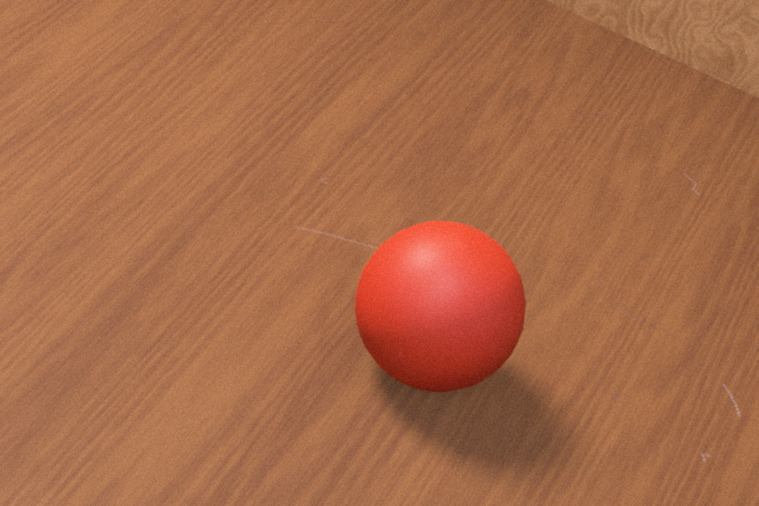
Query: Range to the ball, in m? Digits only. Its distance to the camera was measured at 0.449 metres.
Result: 0.449
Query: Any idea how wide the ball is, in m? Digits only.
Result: 0.039
